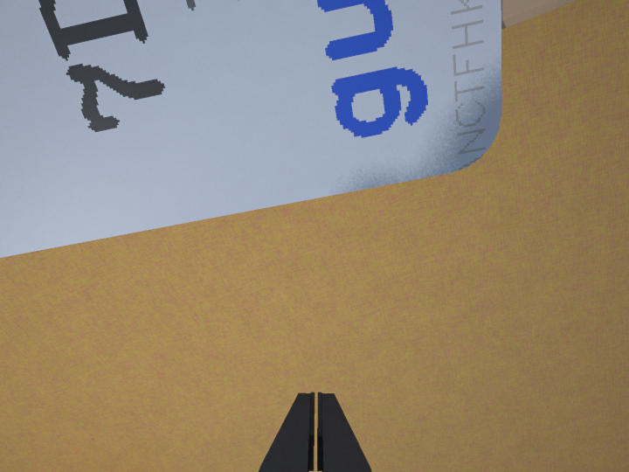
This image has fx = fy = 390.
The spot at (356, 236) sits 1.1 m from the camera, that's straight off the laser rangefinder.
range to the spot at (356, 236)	1.1 m.
